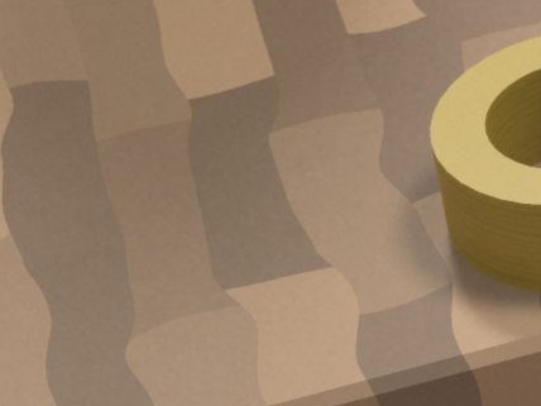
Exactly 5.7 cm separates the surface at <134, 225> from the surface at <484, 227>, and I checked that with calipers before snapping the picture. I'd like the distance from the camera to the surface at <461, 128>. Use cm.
46.6
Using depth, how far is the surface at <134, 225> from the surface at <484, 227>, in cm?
5.7
